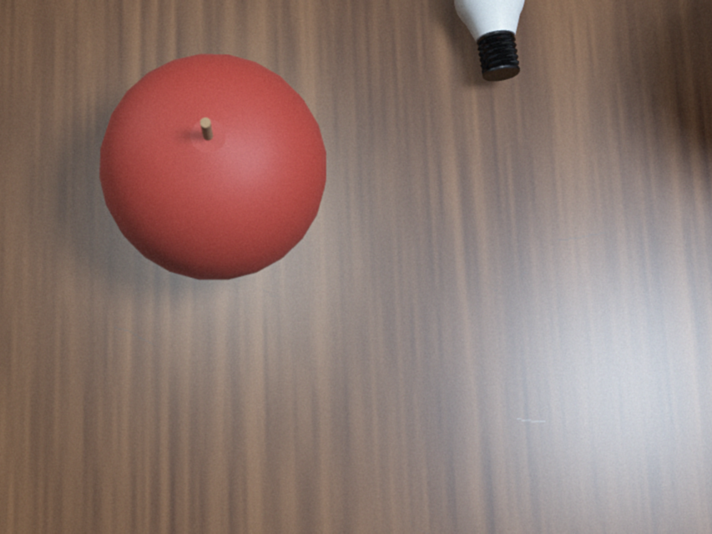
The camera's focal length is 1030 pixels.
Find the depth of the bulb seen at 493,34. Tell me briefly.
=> Around 30.9 centimeters.
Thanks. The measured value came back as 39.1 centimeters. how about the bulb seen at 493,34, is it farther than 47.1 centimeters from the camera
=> No.
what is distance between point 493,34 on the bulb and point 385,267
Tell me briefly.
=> Straight line: 9.8 centimeters.
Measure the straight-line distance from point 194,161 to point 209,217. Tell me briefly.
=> Straight line: 1.8 centimeters.
